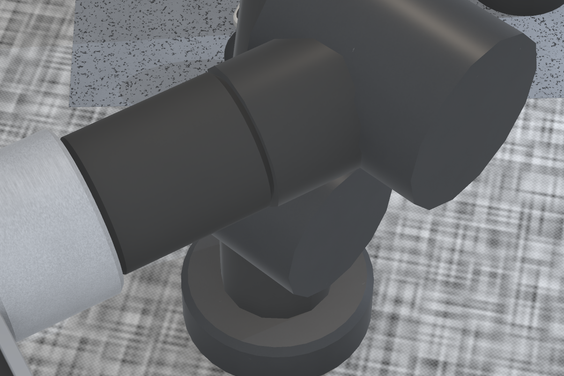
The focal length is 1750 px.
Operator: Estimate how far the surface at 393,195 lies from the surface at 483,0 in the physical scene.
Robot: 178 millimeters.
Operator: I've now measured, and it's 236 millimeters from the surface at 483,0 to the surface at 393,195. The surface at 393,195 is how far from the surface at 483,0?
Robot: 236 millimeters.
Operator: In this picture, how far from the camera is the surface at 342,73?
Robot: 924 millimeters.
